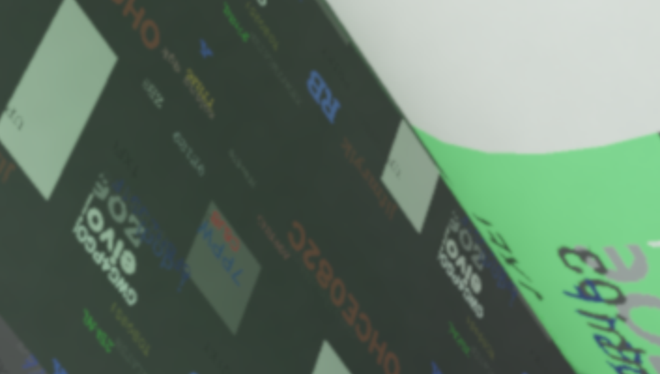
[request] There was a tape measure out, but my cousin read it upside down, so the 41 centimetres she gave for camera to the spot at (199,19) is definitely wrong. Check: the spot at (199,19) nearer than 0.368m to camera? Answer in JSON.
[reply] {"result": true}
